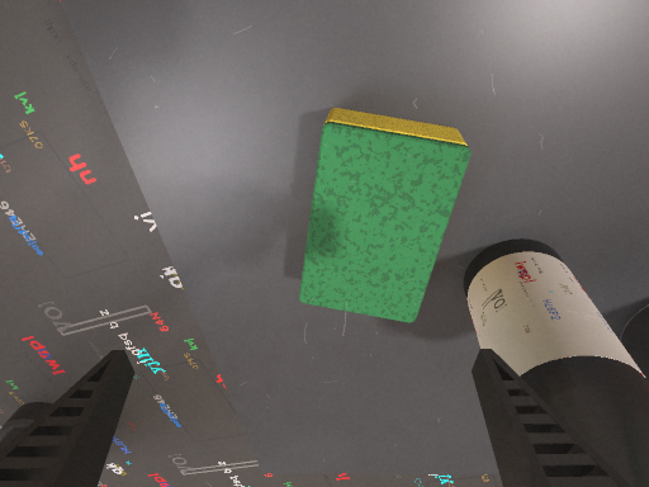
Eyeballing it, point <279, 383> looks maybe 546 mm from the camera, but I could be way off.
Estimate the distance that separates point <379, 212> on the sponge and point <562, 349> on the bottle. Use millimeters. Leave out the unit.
99
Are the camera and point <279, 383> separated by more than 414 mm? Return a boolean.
false
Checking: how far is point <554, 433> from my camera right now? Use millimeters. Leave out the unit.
83
